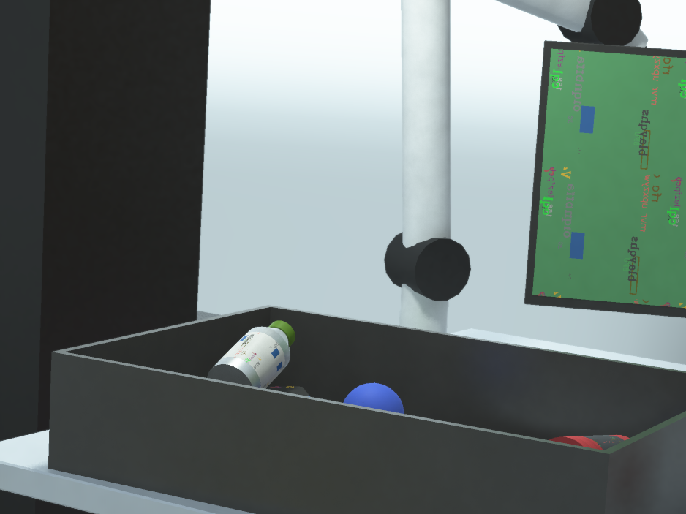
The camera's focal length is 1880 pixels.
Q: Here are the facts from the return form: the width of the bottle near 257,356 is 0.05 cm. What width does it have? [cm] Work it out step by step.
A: 0.05 cm can't be right, so I'll go by the picture.
Distance ≈ 188.6 cm
Endpoints: (238, 341), (274, 377)
Span in pixels = √((274 − 238)² + (377 − 341)²) = 51 px
Actual span = distance × span in pixels / focal length = 188.6 × 51 / 1880 = 5.1 cm
